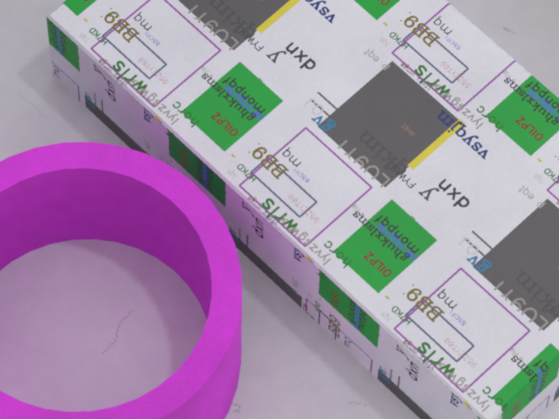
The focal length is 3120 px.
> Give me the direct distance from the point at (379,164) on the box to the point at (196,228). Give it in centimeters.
6 centimeters.
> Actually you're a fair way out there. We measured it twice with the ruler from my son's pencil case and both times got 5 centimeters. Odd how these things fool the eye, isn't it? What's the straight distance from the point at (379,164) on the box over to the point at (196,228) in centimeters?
5 centimeters.
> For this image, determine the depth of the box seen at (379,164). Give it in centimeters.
76.5 centimeters.
